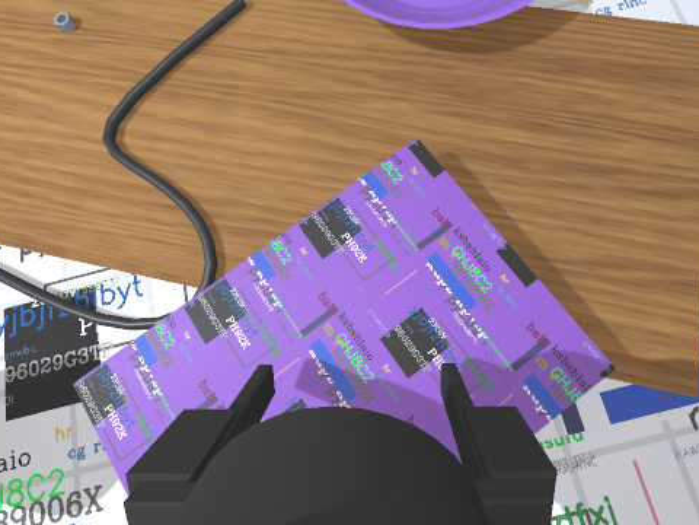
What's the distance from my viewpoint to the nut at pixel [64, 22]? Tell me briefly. Its depth is about 227 millimeters.
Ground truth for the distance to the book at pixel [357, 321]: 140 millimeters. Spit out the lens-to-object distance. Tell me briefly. The camera is 140 millimeters from the book at pixel [357, 321].
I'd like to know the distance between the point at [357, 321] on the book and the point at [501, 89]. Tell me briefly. I get 149 millimeters.
